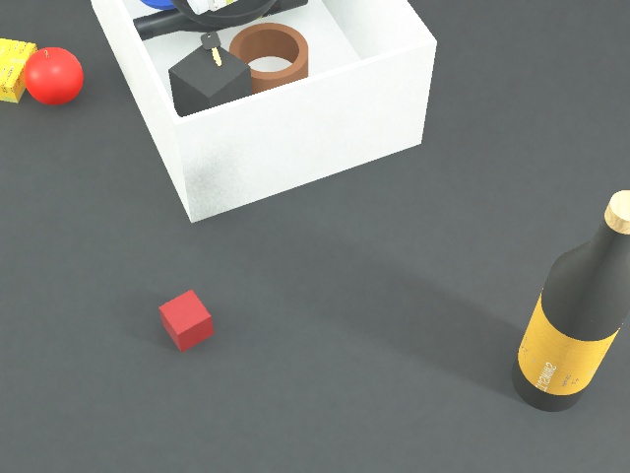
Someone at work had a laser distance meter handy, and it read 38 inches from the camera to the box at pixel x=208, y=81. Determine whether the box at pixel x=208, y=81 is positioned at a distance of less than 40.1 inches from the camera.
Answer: yep
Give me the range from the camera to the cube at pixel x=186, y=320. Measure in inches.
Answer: 33.3
